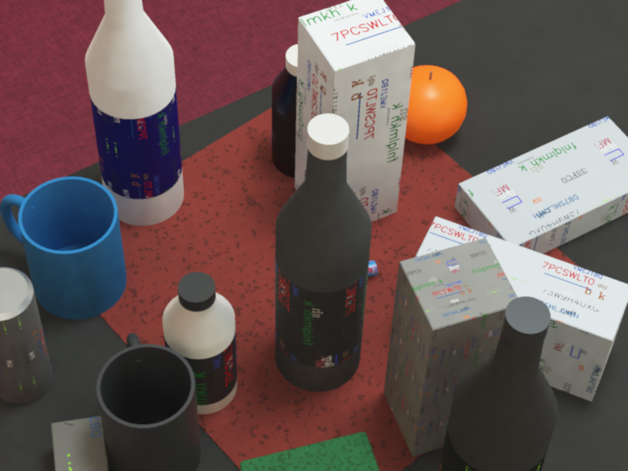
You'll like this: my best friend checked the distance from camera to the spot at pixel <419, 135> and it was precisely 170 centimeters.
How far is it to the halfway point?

85 centimeters

